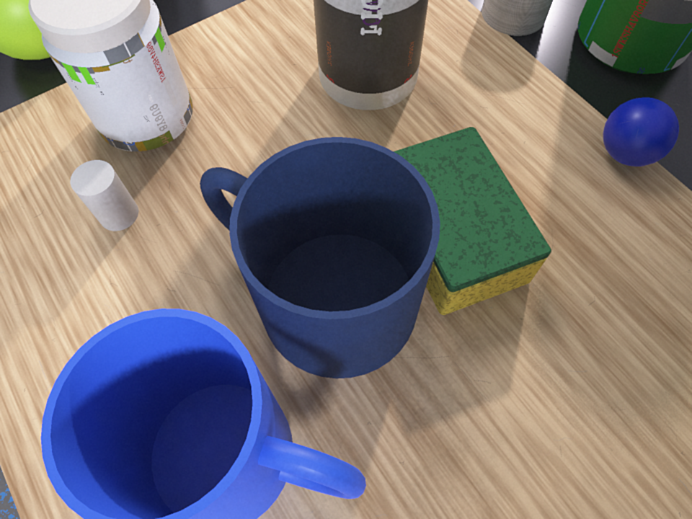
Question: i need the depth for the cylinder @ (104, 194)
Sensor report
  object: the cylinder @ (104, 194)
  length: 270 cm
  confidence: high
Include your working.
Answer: 270 cm can't be right, so I'll go by the picture.
Real size ≈ 4.3 cm
Edges: (82, 163), (125, 227)
Size in pixels = sqrt((125 - 82)^2 + (227 - 163)^2) = 77 px
Focal length ≈ 550 px
Depth = focal length * real size / size in pixels = 550 * 4.3 / 77 = 30.7 cm
